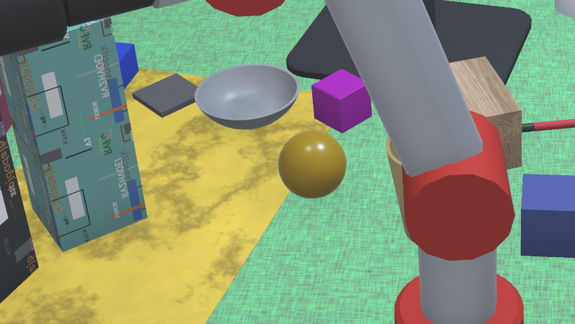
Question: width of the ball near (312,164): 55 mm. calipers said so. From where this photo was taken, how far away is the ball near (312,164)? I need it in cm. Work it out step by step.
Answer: Real span: about 5.5 cm (your figure)
Opposite edges: (288, 140), (336, 188)
Apparent span = sqrt((336 - 288)^2 + (188 - 140)^2) = 68 px
Focal length: about 1240 px
Depth = focal length * real span / apparent span = 1240 * 5.5 / 68 = 100.3 cm
